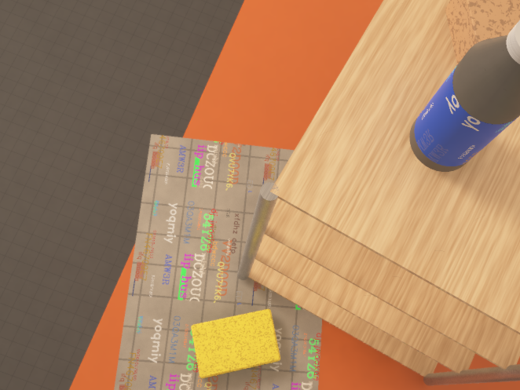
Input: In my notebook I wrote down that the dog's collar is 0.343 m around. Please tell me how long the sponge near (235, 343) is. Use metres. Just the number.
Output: 0.102
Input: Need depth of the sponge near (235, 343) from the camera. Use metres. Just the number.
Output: 0.894
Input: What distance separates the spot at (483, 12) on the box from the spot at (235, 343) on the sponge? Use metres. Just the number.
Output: 0.525
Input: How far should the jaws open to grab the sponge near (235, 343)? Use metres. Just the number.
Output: 0.066
